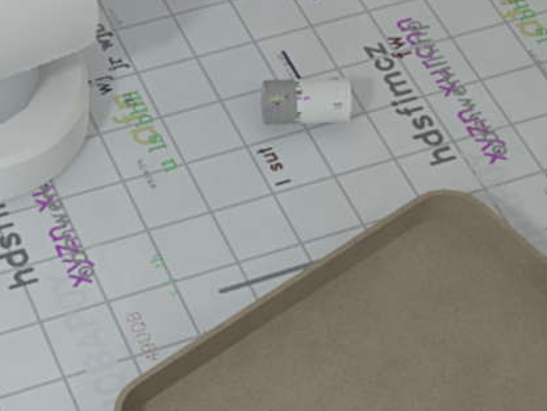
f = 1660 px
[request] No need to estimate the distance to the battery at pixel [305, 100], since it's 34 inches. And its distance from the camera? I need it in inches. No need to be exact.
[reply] 34 inches.
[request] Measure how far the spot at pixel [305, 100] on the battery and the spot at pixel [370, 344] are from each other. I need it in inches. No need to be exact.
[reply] 6 inches.
